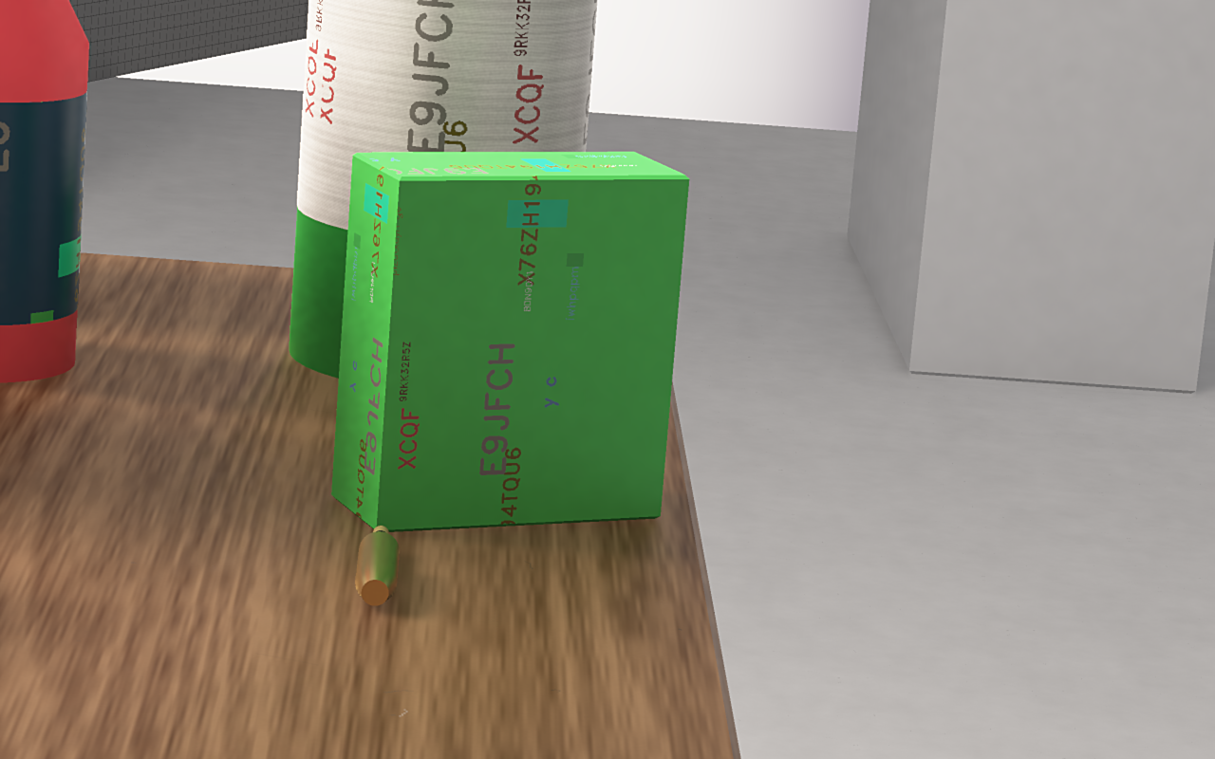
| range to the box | 0.79 meters. |
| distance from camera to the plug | 0.73 meters. |
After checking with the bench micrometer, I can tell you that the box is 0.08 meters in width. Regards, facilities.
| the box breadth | 0.08 meters. |
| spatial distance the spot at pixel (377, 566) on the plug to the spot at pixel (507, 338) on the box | 0.08 meters. |
